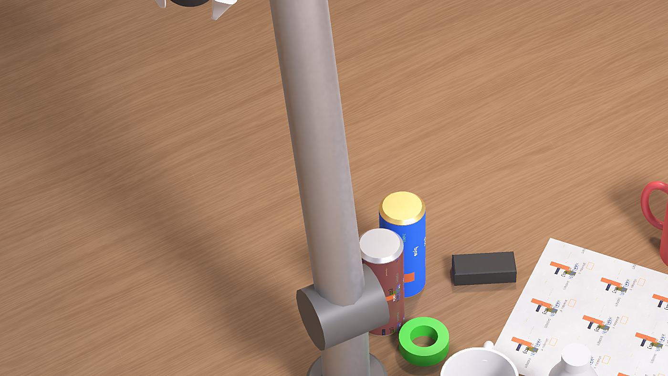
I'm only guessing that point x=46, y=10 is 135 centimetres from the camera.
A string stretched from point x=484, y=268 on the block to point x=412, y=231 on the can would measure 13 centimetres.
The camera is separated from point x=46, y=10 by 227 centimetres.
